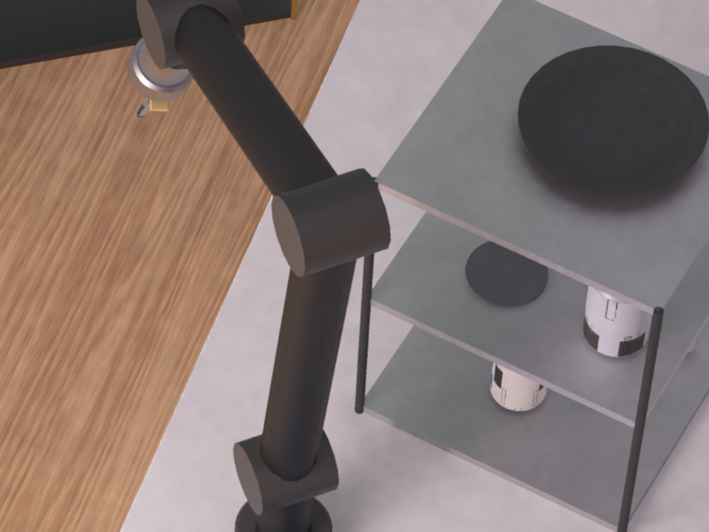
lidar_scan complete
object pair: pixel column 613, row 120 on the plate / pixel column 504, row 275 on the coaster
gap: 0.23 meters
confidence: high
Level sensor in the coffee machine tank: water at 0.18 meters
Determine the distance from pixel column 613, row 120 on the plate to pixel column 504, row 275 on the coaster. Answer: 0.23 meters
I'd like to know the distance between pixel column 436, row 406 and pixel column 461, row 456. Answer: 0.07 meters
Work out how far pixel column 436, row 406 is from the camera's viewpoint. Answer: 4.25 meters
